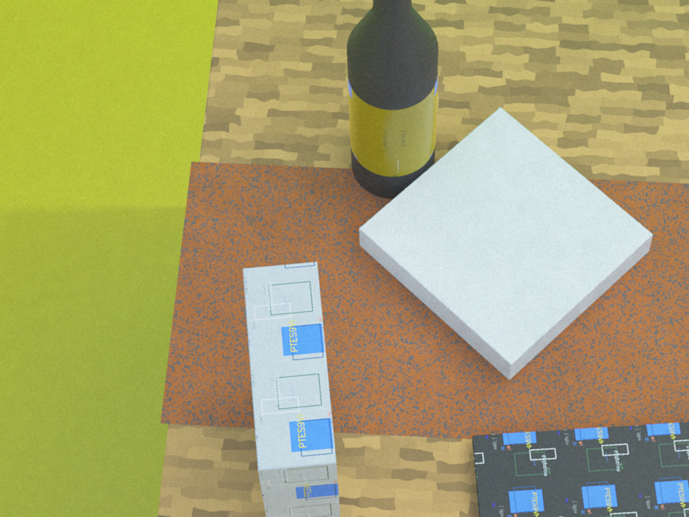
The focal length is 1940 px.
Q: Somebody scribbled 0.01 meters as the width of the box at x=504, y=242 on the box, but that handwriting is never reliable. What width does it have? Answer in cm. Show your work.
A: Depth: about 170.4 cm
Edge pixels: (428, 169), (584, 310)
Size in pixels = sqrt((584 - 428)^2 + (310 - 169)^2) = 210 px
Physical size = depth * size in pixels / focal length = 170.4 * 210 / 1940 = 18.4 cm
